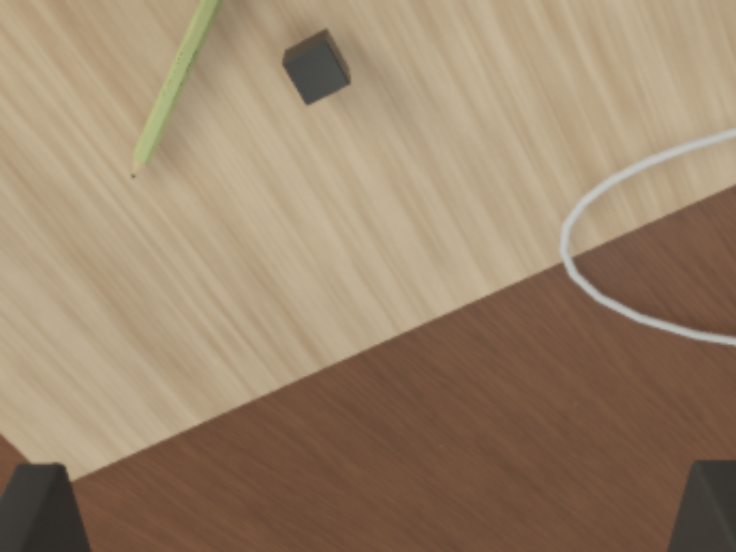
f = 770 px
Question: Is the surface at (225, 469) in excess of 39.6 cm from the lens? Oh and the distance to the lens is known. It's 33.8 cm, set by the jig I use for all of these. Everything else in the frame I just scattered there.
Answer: nope

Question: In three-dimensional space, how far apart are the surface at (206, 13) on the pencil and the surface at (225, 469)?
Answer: 19.8 cm

